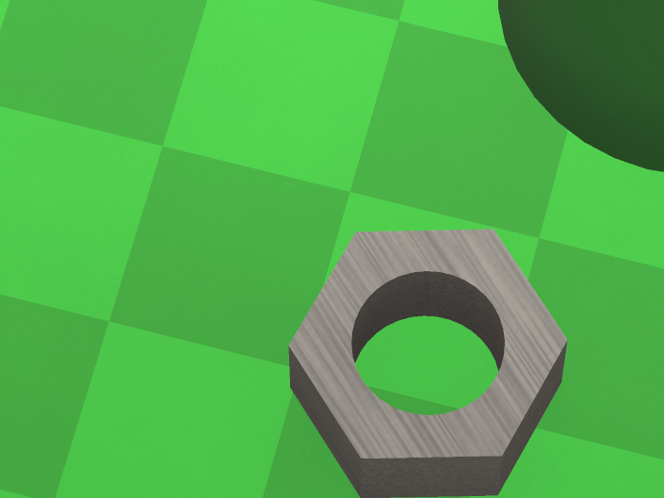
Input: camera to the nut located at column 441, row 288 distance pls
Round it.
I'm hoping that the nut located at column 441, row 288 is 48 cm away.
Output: It's 66 cm away.
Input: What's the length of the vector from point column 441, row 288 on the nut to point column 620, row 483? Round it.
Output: 4 cm
